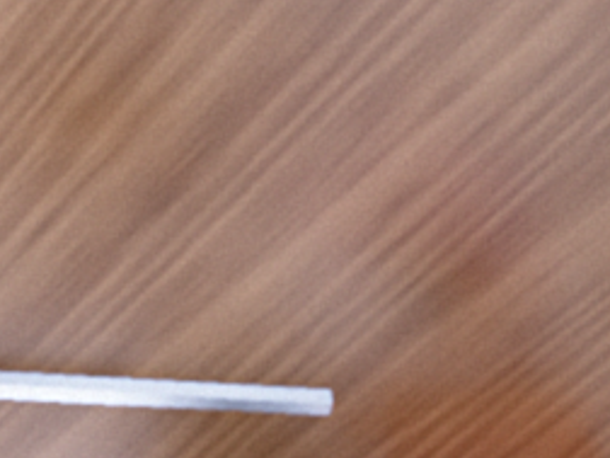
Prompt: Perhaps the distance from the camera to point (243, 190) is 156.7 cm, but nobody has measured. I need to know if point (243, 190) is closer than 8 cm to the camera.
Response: No.

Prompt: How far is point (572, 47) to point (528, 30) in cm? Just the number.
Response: 0.6

